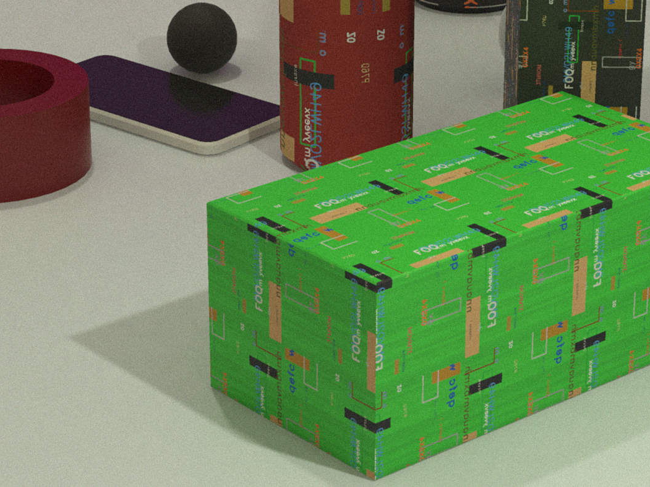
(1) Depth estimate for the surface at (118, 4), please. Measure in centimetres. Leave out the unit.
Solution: 159
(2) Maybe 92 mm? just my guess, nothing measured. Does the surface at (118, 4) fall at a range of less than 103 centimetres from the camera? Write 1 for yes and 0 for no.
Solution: 0
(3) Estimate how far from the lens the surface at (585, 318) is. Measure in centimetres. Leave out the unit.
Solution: 106.2
